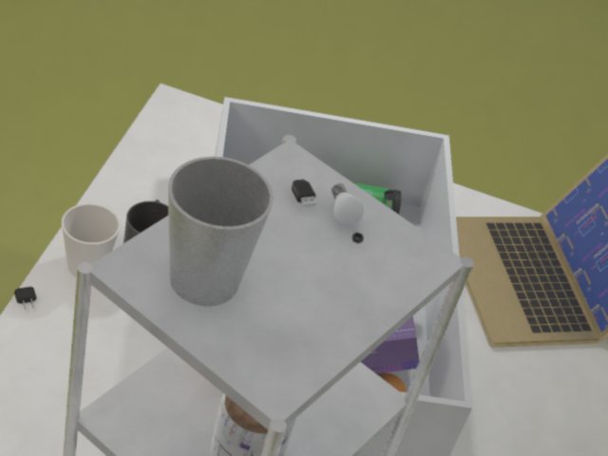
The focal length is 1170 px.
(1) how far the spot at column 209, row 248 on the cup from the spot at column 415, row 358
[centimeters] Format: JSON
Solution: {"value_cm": 84.5}
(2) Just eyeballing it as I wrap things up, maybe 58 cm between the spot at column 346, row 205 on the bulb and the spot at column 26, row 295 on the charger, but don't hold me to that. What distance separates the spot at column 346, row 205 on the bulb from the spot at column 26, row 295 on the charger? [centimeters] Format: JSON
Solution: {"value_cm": 87.6}
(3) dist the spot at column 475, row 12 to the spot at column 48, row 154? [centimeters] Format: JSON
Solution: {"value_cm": 158.5}
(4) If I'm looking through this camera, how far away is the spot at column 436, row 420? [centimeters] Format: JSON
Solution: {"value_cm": 165}
